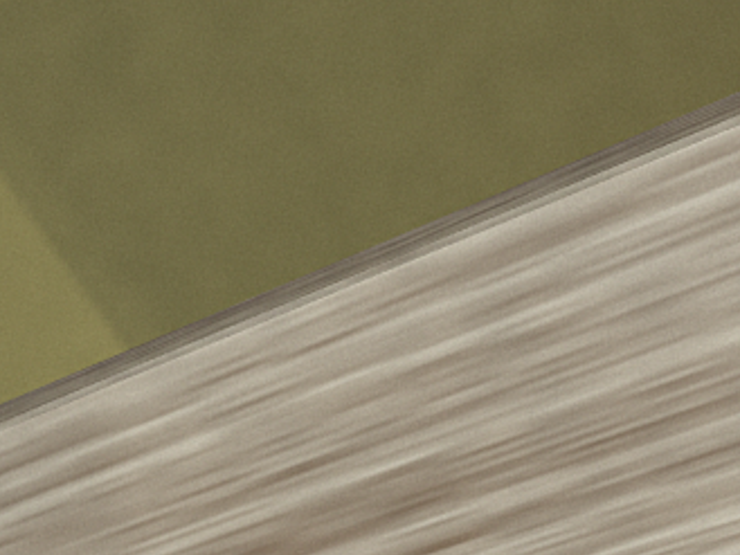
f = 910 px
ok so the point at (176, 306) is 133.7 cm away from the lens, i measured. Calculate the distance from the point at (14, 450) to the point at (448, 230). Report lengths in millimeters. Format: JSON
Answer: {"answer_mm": 187}
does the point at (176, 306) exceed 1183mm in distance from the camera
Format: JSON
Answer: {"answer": true}
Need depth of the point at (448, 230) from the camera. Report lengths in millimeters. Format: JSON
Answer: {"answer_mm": 304}
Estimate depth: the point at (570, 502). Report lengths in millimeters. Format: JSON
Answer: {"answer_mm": 320}
